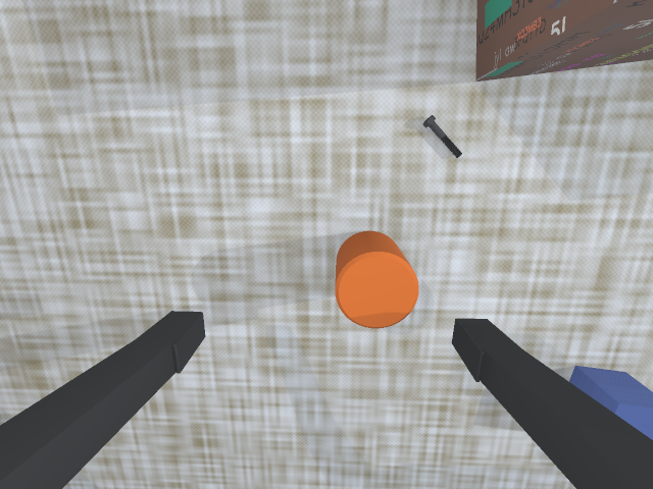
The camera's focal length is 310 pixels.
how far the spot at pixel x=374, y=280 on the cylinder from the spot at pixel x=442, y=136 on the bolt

Looks like 6.8 cm.

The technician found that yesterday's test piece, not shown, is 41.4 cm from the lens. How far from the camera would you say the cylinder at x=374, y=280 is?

Maybe 11.3 cm.

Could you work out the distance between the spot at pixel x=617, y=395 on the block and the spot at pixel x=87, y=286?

Roughly 25.9 cm in a straight line.

